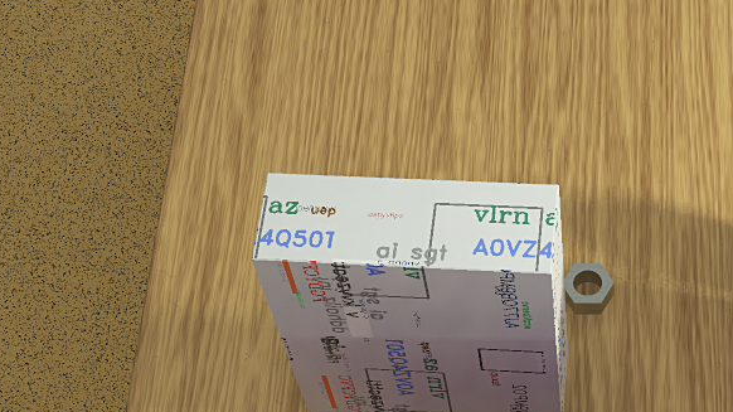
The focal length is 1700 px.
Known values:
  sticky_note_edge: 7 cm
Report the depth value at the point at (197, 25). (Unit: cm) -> 137.1 cm, roughly.
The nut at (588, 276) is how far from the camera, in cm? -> 119.8 cm from the camera.
